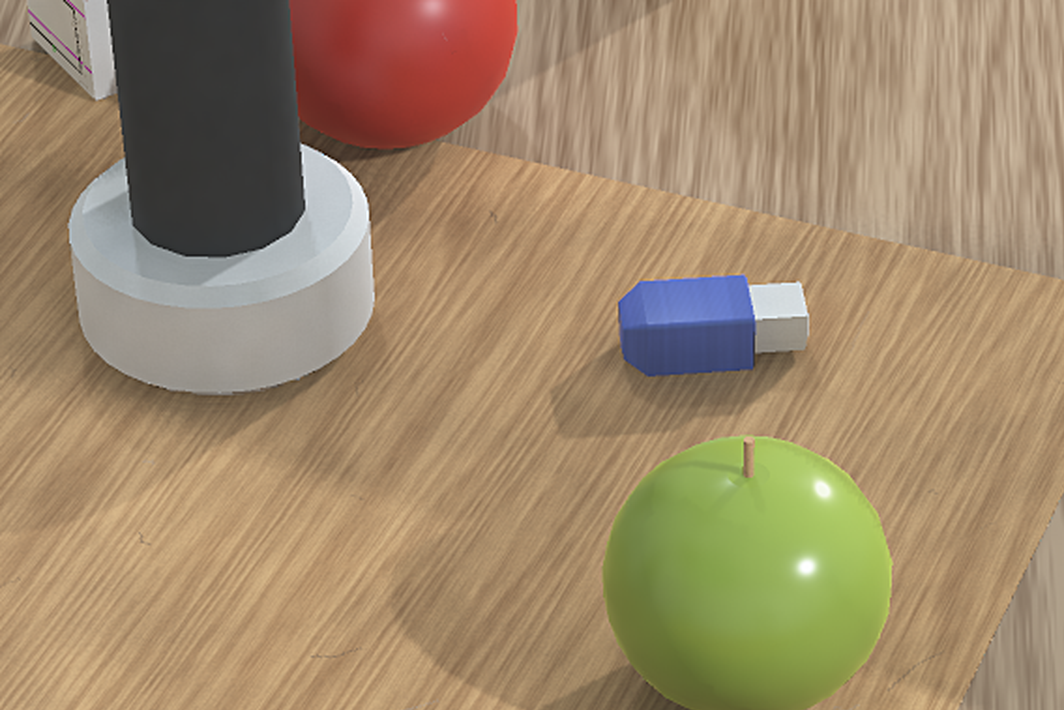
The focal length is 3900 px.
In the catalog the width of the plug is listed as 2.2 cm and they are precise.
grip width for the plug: 2.2 cm
